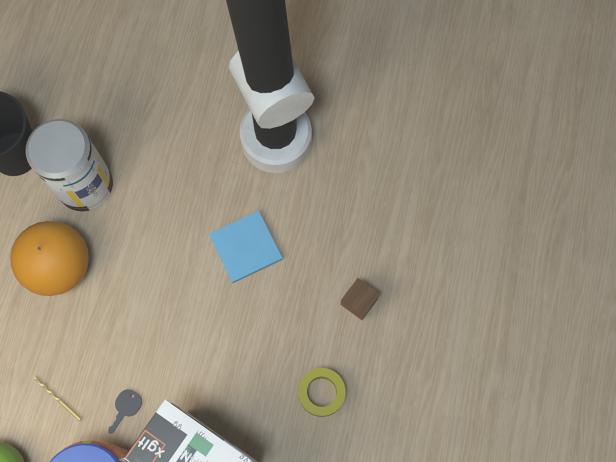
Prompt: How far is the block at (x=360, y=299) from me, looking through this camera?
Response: 94.8cm

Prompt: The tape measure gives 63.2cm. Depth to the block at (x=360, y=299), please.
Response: 63.2cm

